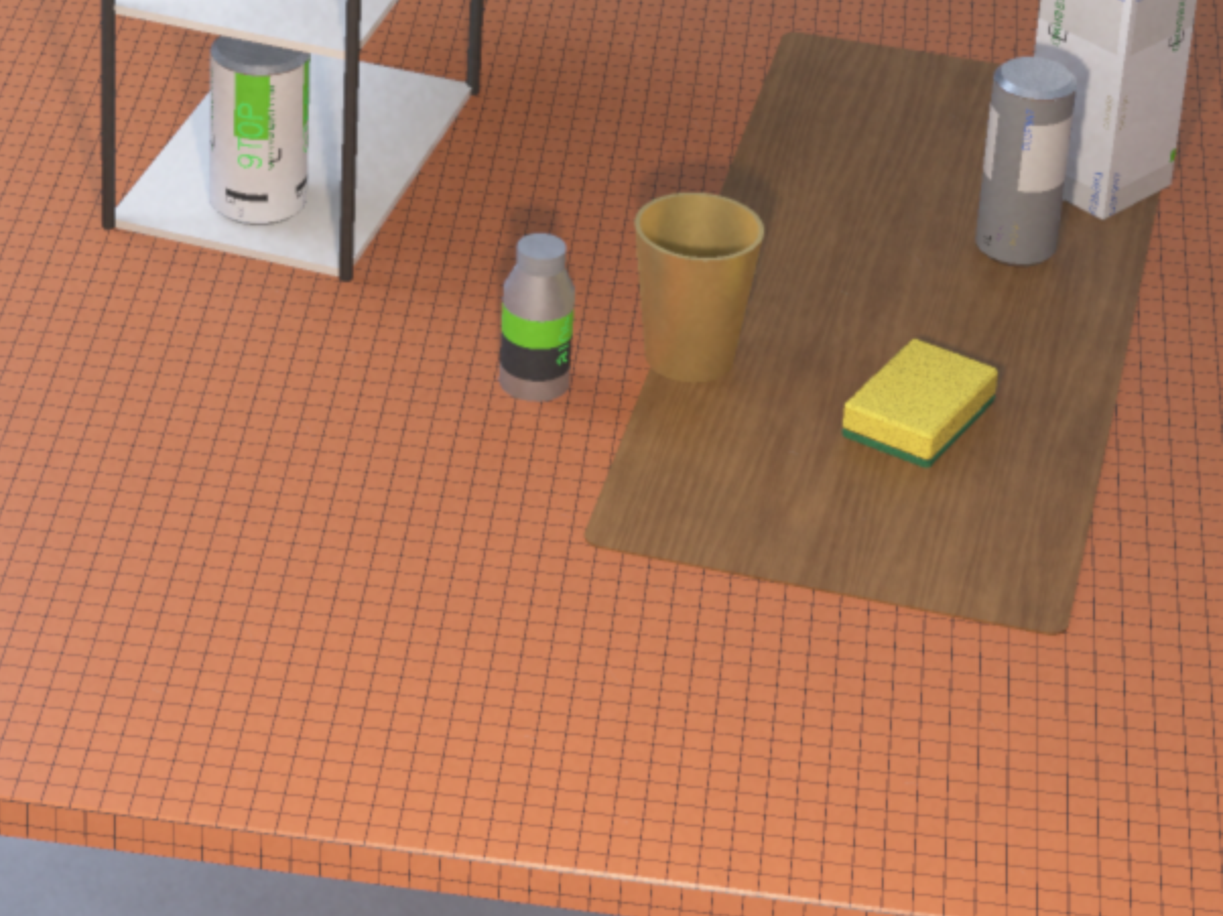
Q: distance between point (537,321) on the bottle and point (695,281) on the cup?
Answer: Somewhere around 0.3 feet.
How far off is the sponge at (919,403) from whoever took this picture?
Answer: 8.2 feet, roughly.
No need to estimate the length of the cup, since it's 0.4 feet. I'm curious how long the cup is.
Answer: 0.4 feet end to end.
